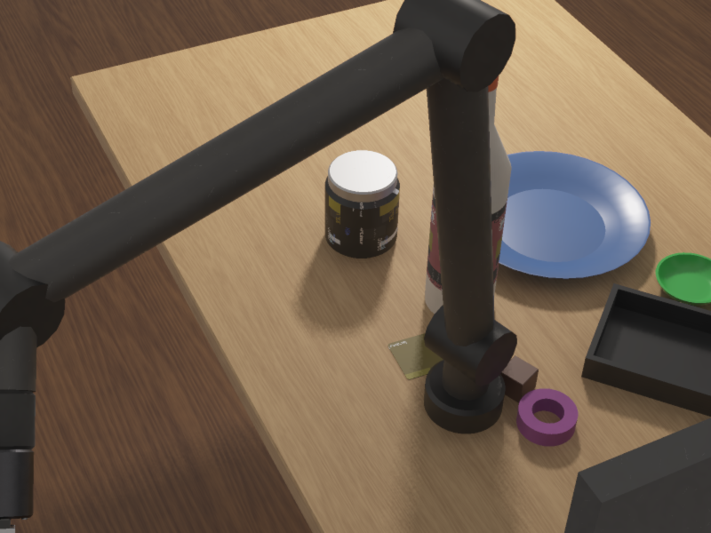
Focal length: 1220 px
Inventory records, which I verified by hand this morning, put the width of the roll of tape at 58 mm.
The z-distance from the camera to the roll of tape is 1197 mm.
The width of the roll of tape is 58 mm.
